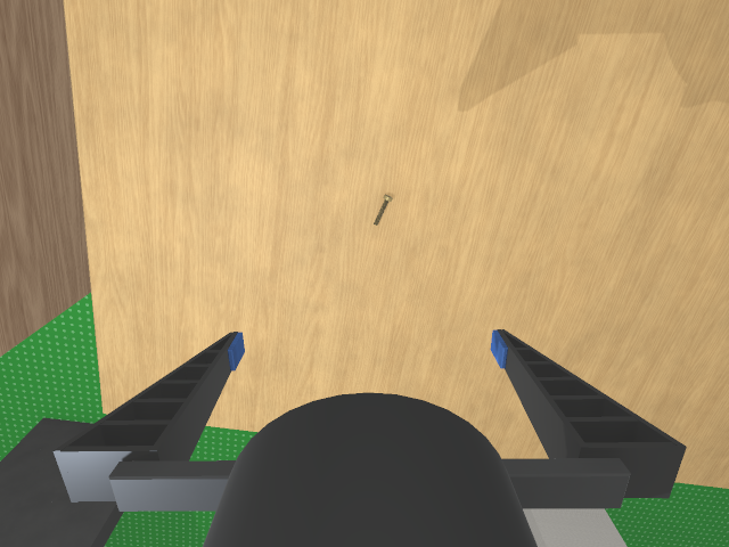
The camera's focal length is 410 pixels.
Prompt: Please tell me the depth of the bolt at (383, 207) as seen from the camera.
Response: 16.7 inches.

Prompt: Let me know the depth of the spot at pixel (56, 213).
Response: 26.9 inches.

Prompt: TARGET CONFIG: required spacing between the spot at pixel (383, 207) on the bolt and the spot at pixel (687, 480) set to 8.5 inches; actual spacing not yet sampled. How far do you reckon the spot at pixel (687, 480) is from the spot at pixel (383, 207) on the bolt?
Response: 23.6 inches.

